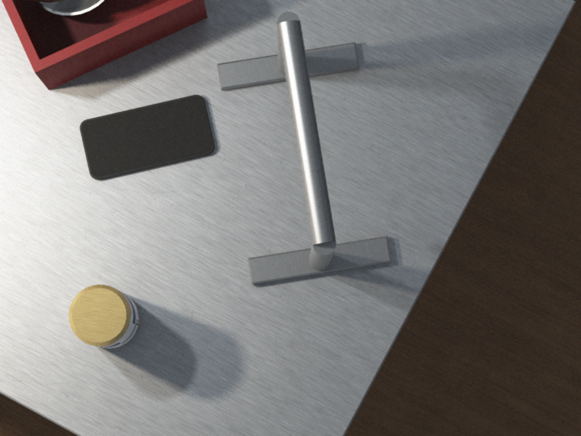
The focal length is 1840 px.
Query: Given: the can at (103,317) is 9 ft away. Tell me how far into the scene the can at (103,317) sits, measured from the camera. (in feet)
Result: 9 ft
